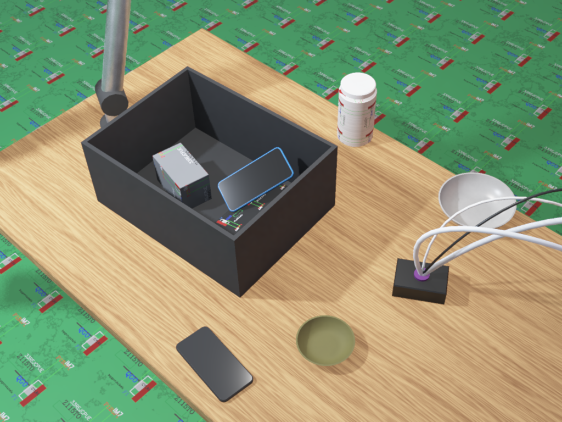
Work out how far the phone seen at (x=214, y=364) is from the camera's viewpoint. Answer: The camera is 1.39 m from the phone seen at (x=214, y=364).
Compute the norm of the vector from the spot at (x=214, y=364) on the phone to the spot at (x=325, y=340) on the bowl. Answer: ~0.2 m
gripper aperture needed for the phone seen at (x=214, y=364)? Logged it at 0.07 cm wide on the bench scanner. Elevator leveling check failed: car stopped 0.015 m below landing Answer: Roughly 0.07 m. The 0.07 cm figure must have the wrong number or unit.
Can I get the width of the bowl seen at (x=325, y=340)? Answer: That'd be about 0.1 m.
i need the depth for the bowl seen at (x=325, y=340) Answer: Close to 1.43 m.
